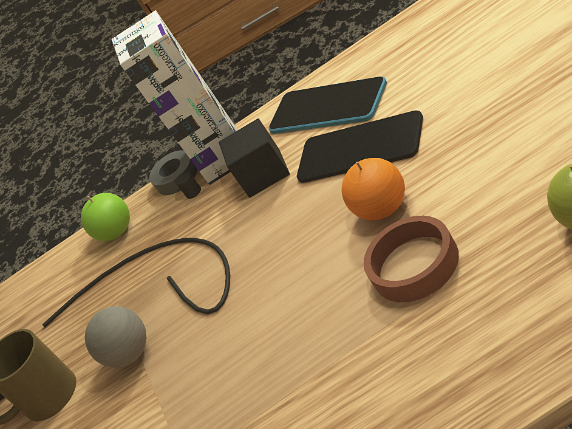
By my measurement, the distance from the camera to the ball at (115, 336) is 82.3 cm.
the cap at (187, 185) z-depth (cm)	96.5
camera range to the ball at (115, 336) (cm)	82.3
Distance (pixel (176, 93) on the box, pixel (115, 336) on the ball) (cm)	22.3
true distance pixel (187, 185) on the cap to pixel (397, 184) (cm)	23.5
